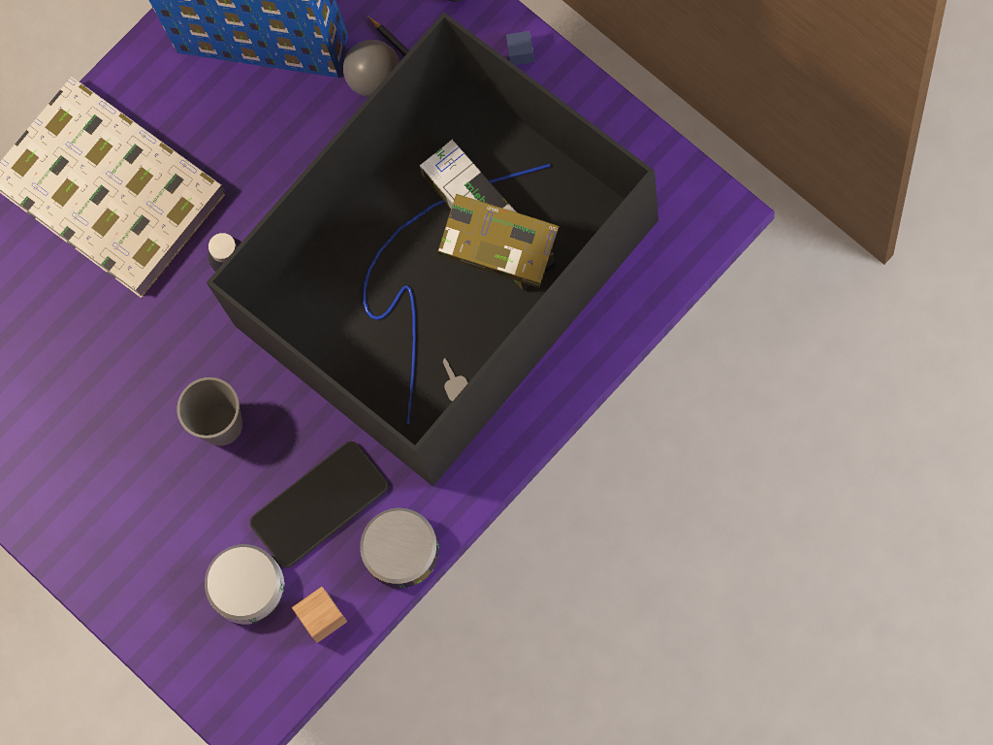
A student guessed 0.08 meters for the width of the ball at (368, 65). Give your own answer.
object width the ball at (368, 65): 0.06 meters.
